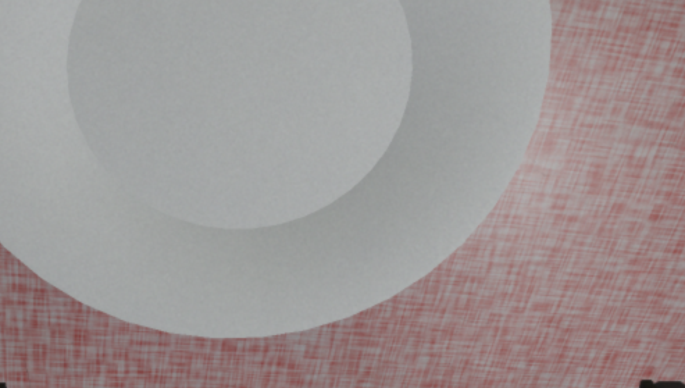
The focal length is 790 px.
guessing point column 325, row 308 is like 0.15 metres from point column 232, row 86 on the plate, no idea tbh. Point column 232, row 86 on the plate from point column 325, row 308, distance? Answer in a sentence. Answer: Measured point to point, point column 232, row 86 on the plate and point column 325, row 308 are 0.098 metres apart.
